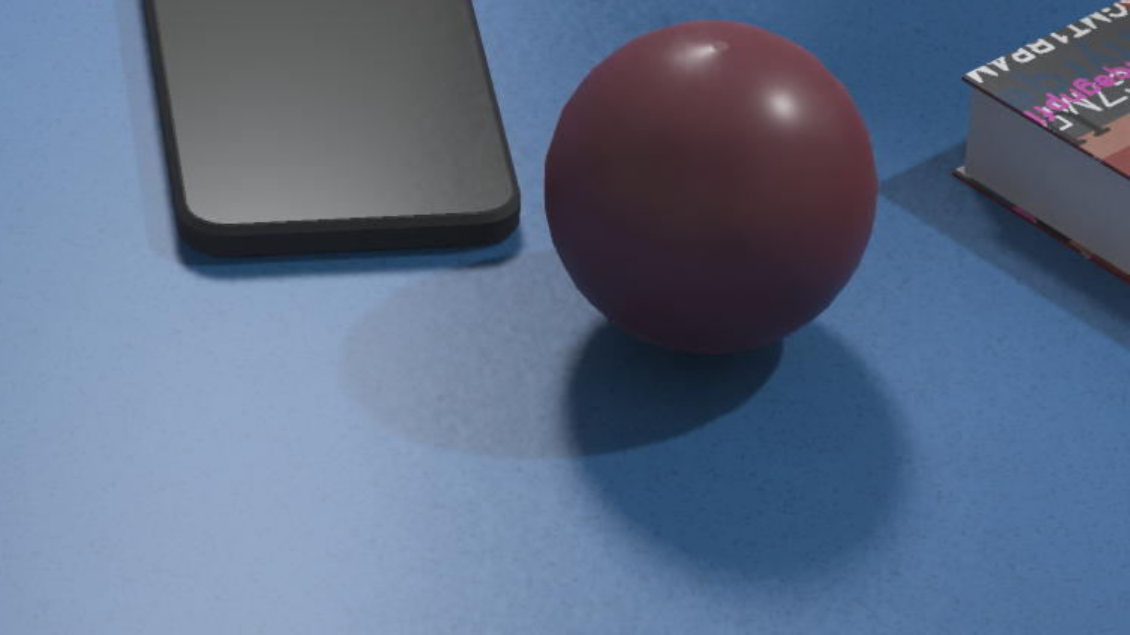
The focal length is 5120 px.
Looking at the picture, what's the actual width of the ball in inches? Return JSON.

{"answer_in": 2.6}

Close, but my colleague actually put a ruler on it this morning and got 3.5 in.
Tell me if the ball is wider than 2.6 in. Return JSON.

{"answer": true}

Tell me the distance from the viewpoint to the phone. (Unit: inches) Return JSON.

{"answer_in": 58.9}

